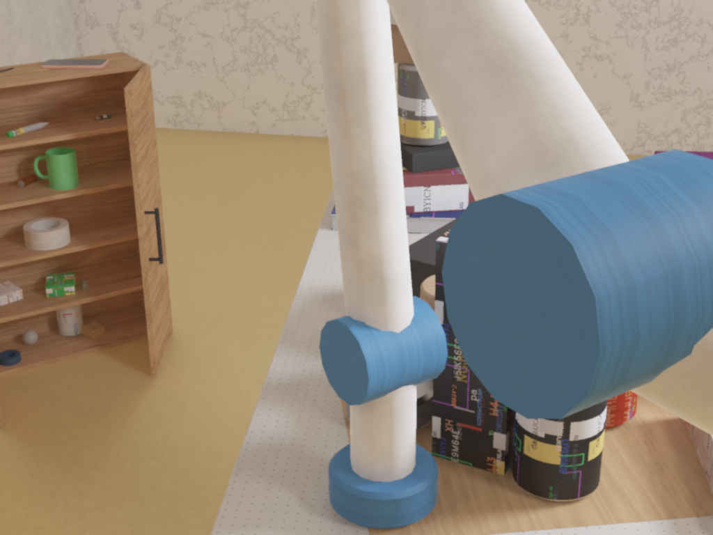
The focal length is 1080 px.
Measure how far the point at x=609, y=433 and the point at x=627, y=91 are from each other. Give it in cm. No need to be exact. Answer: 359 centimeters
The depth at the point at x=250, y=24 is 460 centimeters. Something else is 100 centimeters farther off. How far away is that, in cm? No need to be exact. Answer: 560 centimeters
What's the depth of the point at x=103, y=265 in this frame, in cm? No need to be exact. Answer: 299 centimeters
